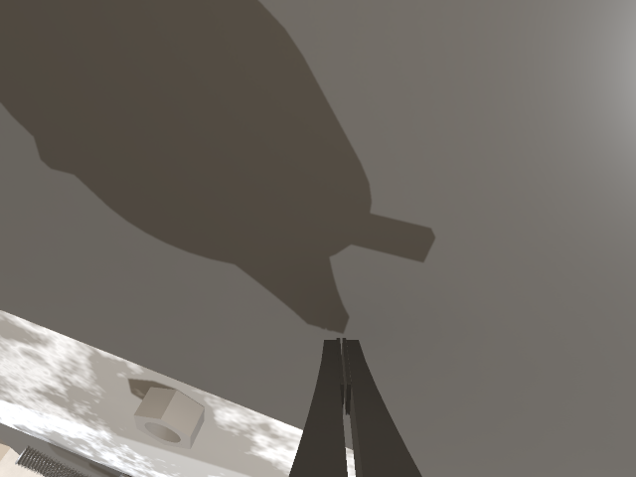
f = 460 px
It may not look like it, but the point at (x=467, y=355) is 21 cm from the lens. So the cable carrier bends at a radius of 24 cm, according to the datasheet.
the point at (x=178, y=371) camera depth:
30.9 cm
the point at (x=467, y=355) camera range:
21 cm
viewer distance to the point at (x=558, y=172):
13.9 cm
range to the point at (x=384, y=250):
18.1 cm
